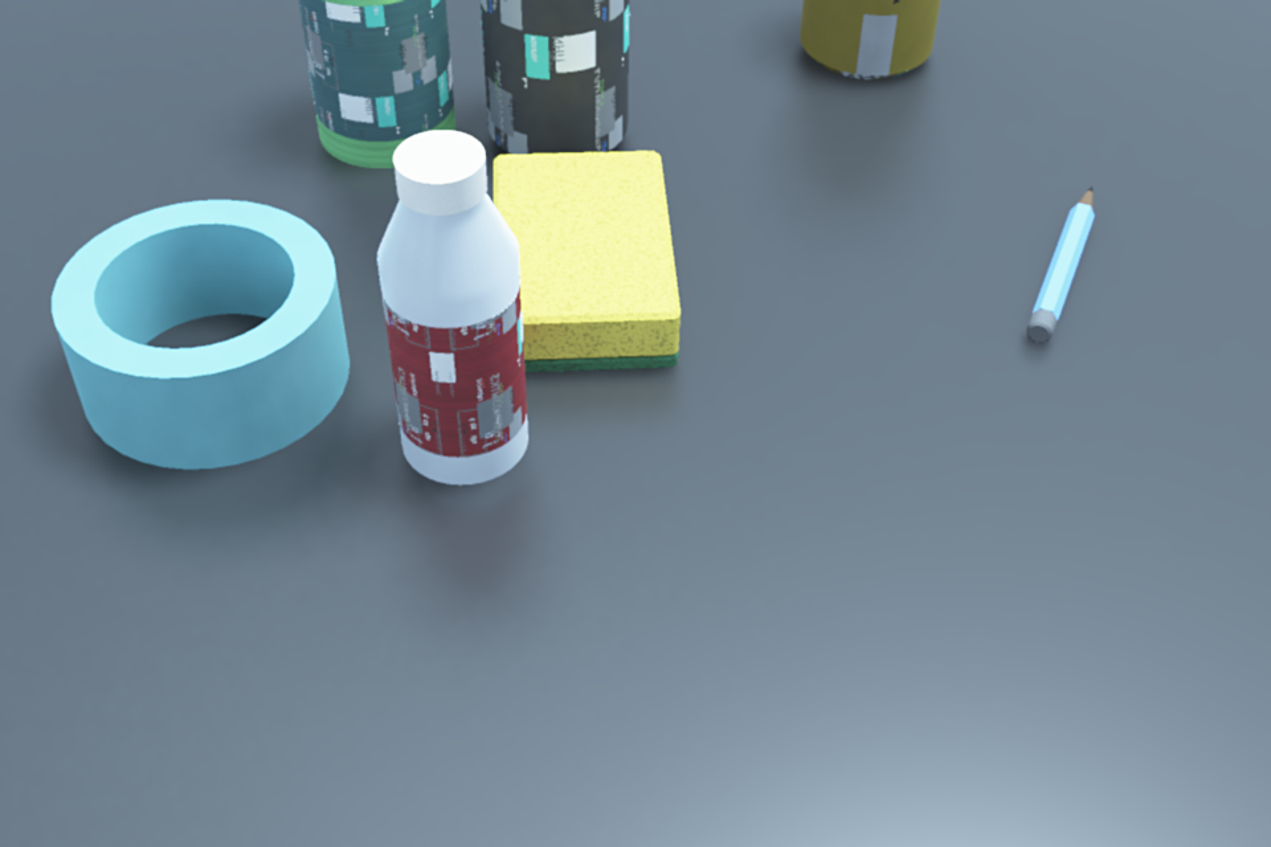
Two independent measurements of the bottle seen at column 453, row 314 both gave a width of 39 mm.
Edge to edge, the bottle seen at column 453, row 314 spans 39 mm.
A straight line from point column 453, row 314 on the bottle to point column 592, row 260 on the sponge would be 101 mm long.
